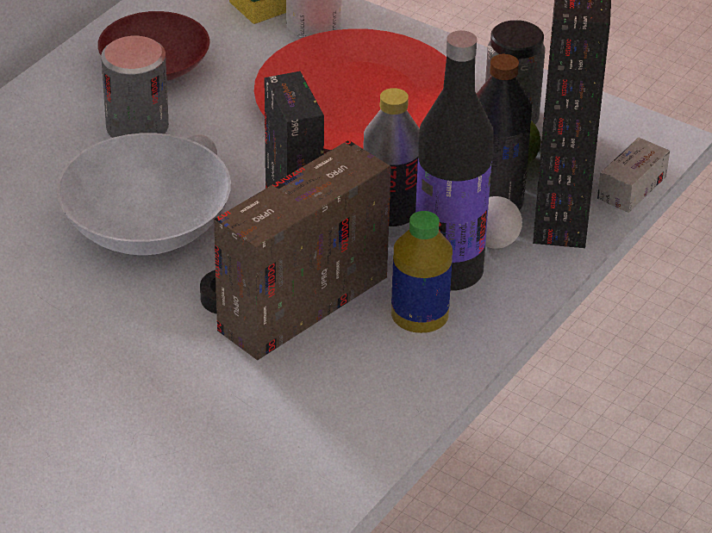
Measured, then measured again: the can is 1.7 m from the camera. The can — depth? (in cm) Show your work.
Distance from the camera ≈ 170.0 cm (as stated)
There's nothing to calculate: the depth is 170.0 cm.
